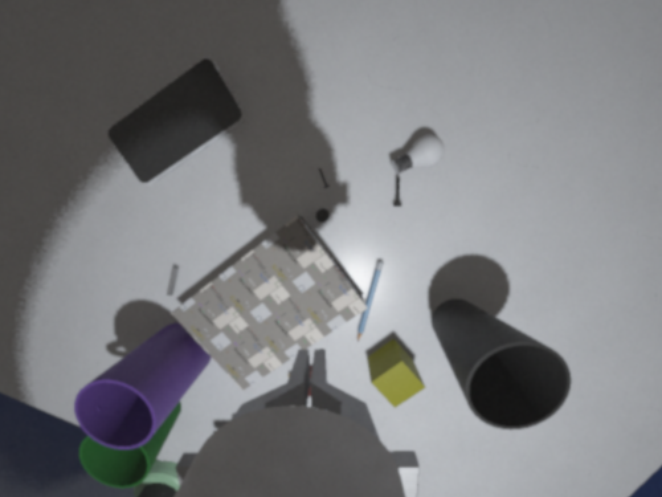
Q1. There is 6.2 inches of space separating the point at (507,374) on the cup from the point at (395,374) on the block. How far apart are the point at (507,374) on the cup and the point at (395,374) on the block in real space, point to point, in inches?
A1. I get 6.2 inches.

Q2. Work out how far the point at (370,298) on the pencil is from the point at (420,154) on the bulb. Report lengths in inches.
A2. I get 9.5 inches.

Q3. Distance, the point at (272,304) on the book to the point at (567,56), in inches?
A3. Straight line: 22.5 inches.

